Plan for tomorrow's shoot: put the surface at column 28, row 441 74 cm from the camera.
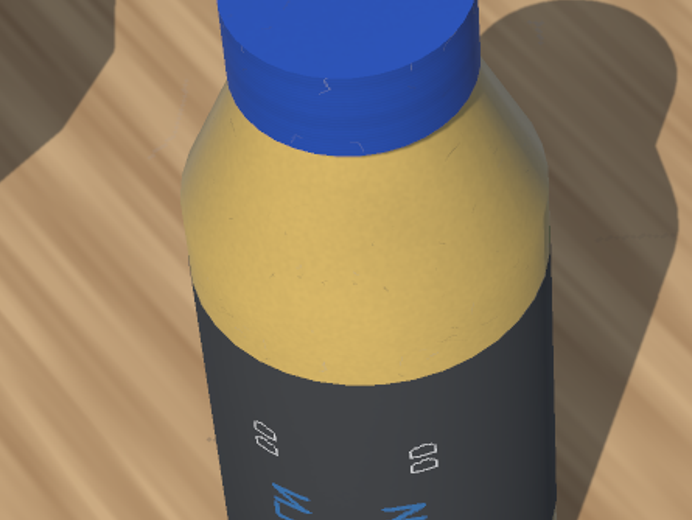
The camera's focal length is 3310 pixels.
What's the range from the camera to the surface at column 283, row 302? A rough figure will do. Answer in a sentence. The surface at column 283, row 302 is at a depth of 39 cm.
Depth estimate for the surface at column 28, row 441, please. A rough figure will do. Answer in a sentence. The distance from the camera to the surface at column 28, row 441 is 48 cm.
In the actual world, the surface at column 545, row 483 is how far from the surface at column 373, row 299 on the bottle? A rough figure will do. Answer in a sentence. The 3D distance between the surface at column 373, row 299 on the bottle and the surface at column 545, row 483 comes to 6 cm.
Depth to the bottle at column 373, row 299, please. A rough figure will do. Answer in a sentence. The bottle at column 373, row 299 has a depth from the camera of 39 cm.
